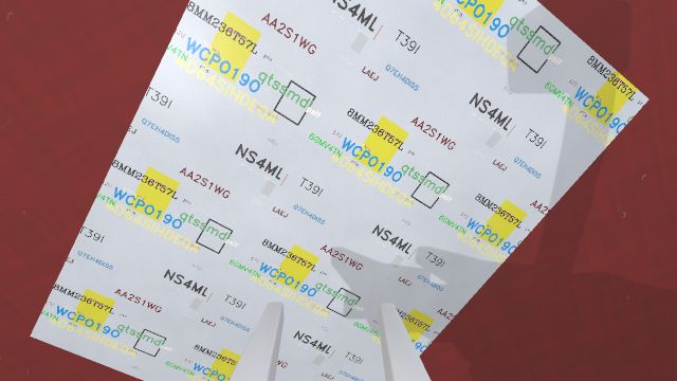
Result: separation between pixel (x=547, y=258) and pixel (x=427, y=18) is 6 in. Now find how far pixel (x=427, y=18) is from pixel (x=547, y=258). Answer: That's given as 6 in.
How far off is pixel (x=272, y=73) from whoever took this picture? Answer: The depth is 6.8 in.
